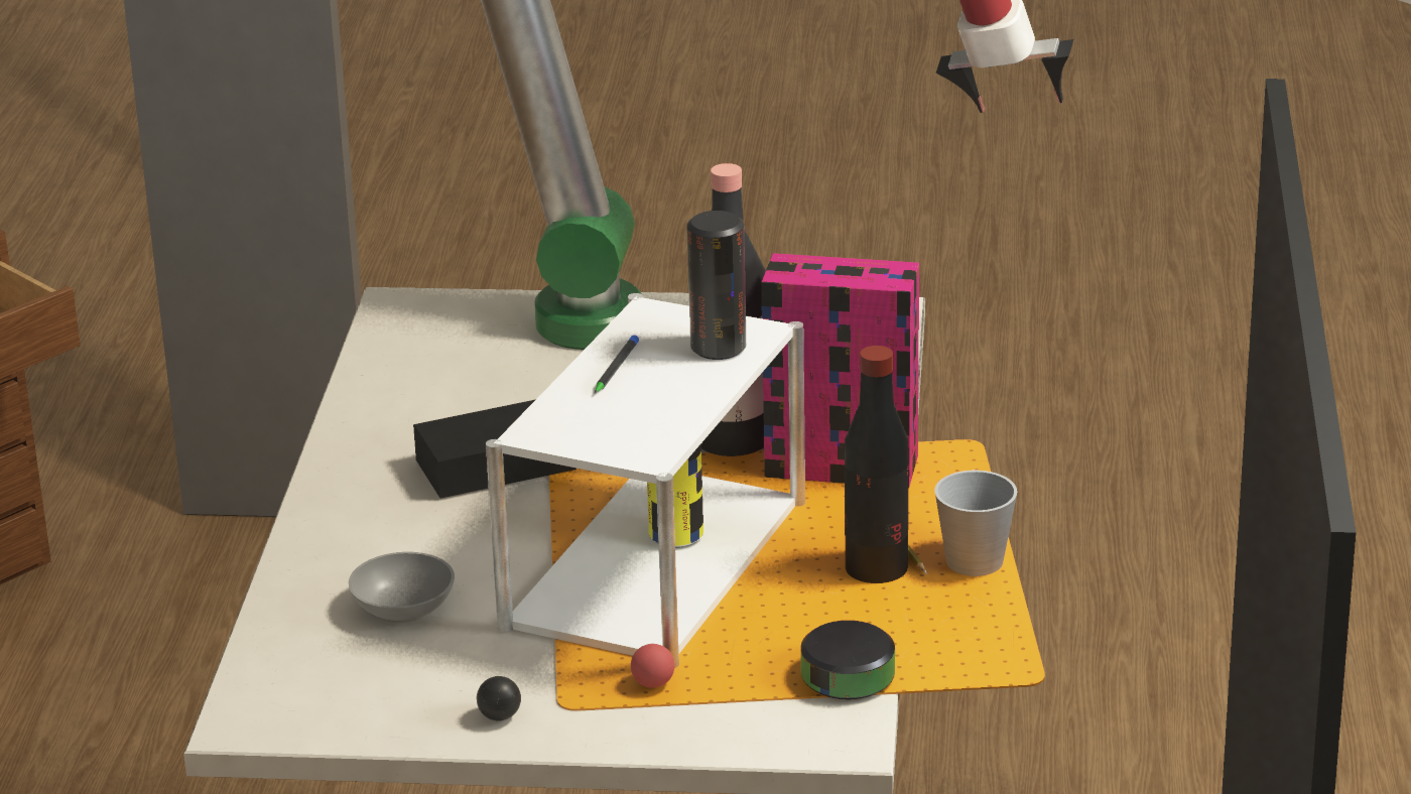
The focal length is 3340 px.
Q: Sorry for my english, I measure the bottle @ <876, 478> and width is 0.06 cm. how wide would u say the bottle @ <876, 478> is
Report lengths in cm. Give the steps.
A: 0.06 cm can't be right, so I'll go by the picture.
Distance from the camera ≈ 311.0 cm
Opposite edges: (845, 464), (908, 464)
Apparent size = 908 - 845 = 63 px
Physical size = distance from the camera * apparent size / focal length = 311.0 * 63 / 3340 = 5.9 cm
